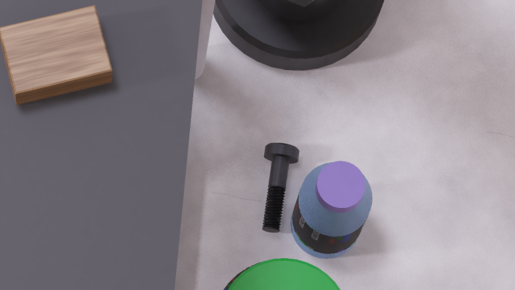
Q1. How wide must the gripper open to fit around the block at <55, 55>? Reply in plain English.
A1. The block at <55, 55> has a width of 0.2 ft.

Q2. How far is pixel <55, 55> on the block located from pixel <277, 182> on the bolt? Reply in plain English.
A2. Measured point to point, pixel <55, 55> on the block and pixel <277, 182> on the bolt are 1.2 ft apart.

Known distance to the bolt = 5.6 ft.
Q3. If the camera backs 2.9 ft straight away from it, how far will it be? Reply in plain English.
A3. Going by the figure you gave, it's 8.5 ft.

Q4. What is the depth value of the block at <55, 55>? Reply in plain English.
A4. The block at <55, 55> sits 4.5 ft from the camera.

